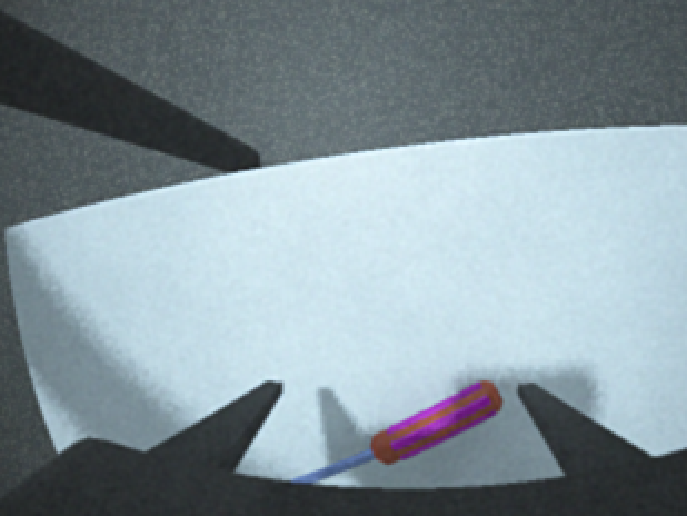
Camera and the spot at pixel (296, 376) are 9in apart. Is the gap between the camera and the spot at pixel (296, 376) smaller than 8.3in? No
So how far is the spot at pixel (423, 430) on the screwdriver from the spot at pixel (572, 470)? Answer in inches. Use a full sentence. From the spot at pixel (423, 430) on the screwdriver to the spot at pixel (572, 470) it is 4.3in.
